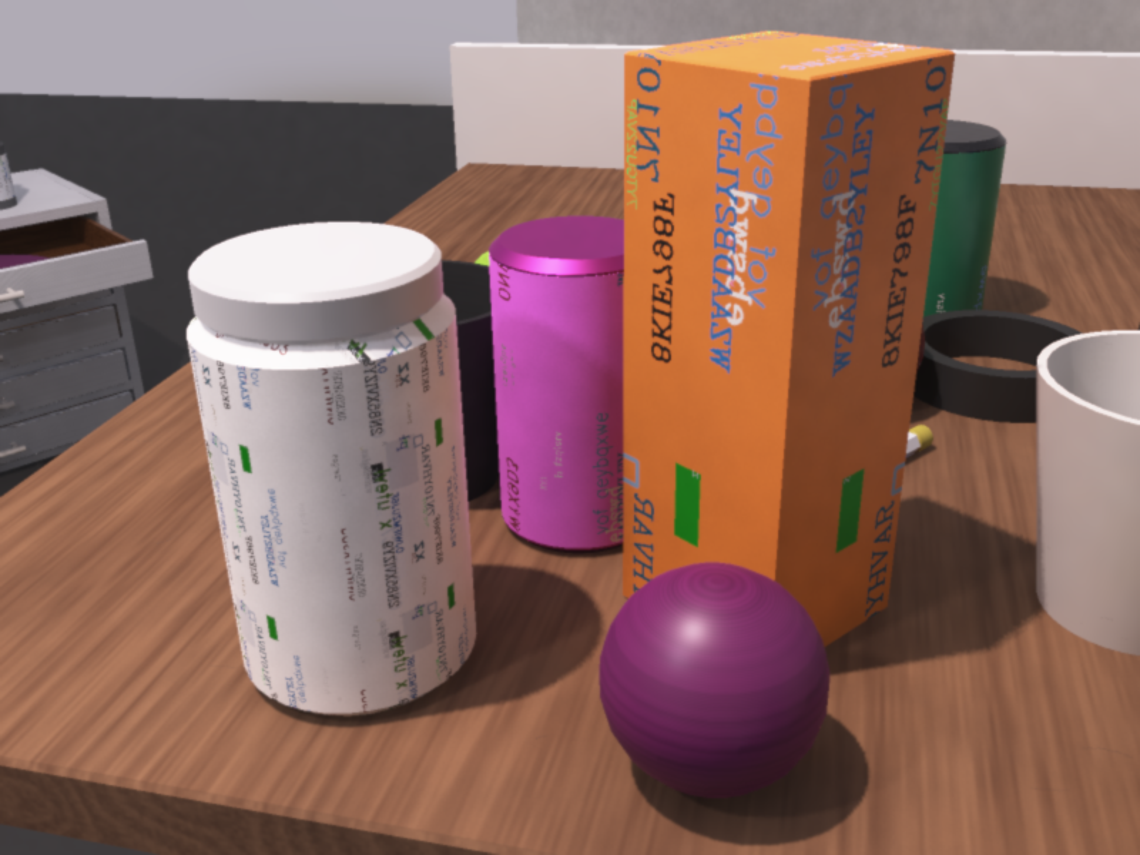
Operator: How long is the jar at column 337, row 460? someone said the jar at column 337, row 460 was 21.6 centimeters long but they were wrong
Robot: around 15.5 centimeters
